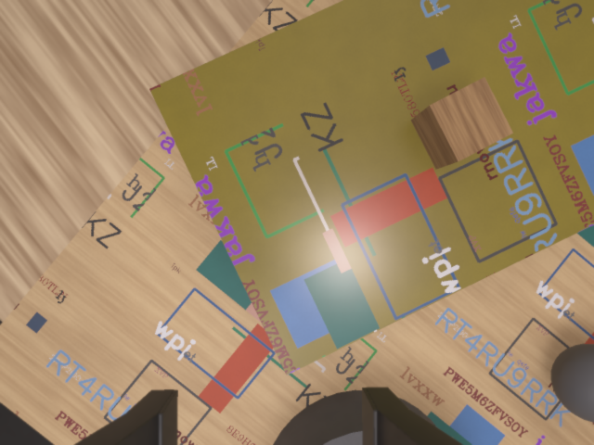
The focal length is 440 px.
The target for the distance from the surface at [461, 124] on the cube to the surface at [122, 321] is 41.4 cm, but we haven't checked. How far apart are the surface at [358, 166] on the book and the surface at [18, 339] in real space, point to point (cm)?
About 20.8 cm.

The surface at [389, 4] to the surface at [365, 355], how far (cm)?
About 19.2 cm.

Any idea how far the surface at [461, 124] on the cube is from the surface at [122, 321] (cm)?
About 20.4 cm.

